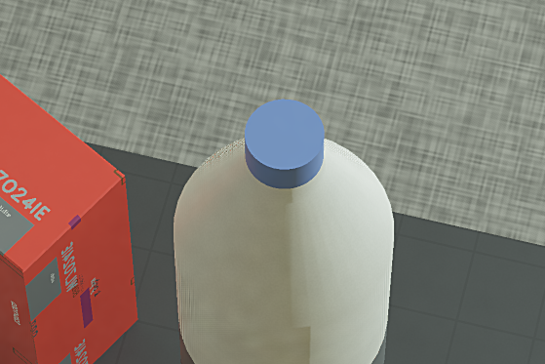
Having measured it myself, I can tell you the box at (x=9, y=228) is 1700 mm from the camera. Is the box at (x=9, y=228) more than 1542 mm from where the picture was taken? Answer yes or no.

Yes

